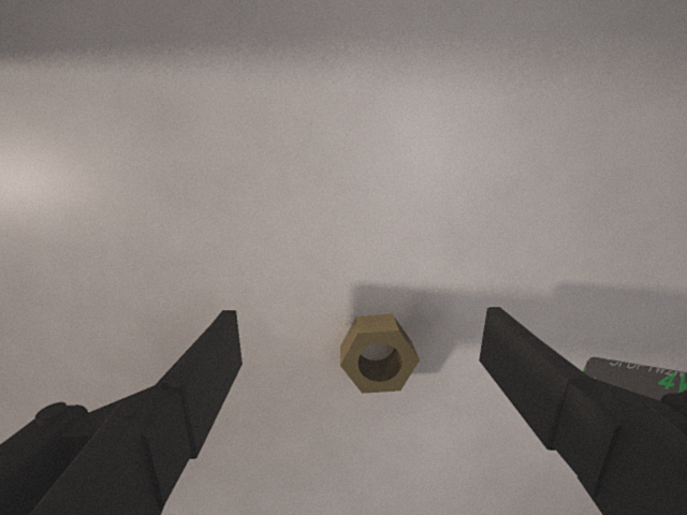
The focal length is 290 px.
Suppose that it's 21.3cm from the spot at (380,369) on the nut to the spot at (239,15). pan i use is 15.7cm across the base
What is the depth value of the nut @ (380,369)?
18.5cm
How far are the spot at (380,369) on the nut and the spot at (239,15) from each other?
21.3cm
